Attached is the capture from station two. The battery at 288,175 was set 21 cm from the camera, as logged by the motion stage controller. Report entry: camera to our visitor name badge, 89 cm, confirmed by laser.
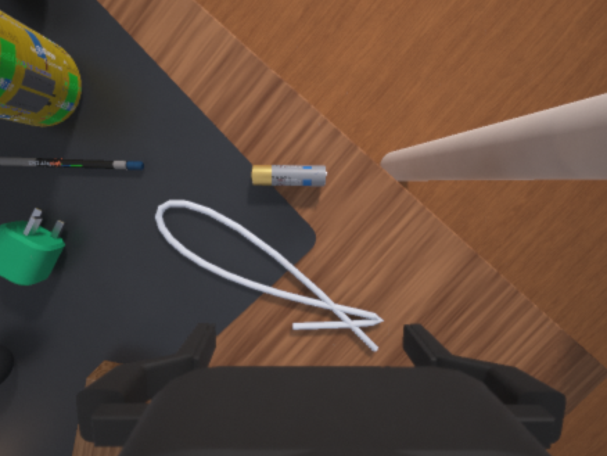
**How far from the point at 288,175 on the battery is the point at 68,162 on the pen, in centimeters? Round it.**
About 15 cm.

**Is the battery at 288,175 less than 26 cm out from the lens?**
Yes.

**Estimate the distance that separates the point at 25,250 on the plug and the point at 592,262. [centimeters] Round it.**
About 110 cm.

